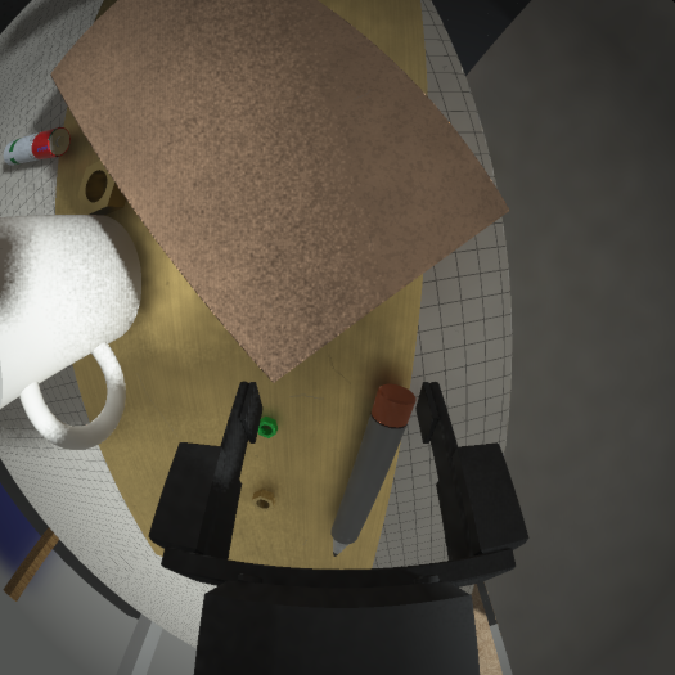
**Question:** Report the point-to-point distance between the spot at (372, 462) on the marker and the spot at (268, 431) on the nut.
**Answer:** 5.6 cm

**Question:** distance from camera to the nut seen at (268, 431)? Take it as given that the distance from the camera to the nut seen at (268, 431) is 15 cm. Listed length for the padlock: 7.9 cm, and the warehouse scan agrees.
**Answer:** 15 cm

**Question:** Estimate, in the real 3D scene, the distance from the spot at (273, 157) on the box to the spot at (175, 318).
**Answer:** 9.5 cm

